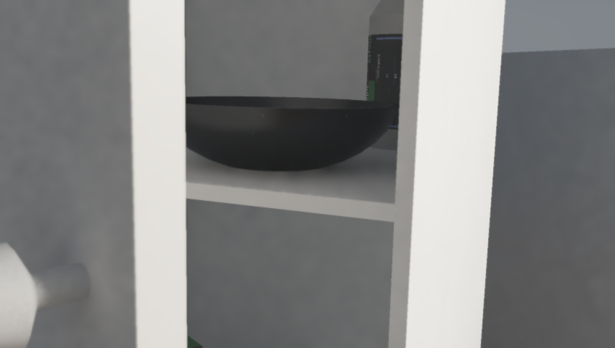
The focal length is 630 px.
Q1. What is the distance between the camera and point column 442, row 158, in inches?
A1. ~12.2 inches

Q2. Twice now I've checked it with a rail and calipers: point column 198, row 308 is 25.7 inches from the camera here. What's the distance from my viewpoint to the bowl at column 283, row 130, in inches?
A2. ~11.4 inches

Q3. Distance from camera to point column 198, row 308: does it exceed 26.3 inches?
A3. no

